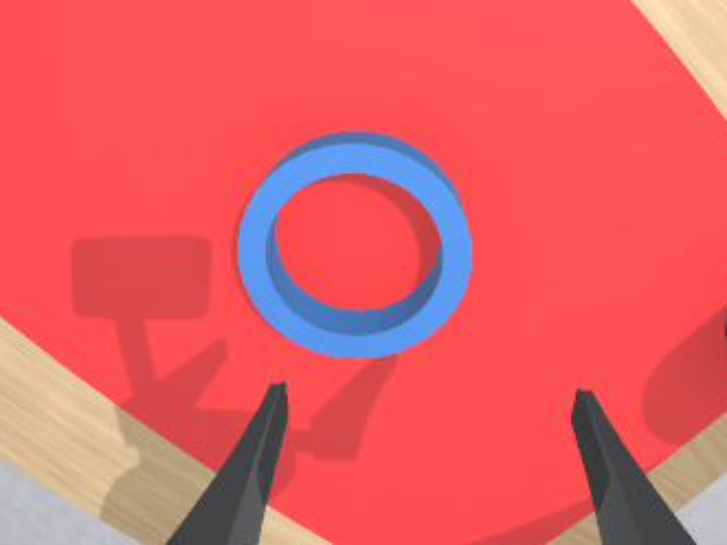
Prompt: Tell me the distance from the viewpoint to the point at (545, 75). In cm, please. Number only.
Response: 25.7

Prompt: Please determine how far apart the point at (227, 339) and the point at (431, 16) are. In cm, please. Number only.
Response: 18.4

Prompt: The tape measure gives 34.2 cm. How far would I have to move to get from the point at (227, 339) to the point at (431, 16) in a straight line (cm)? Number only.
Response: 34.2

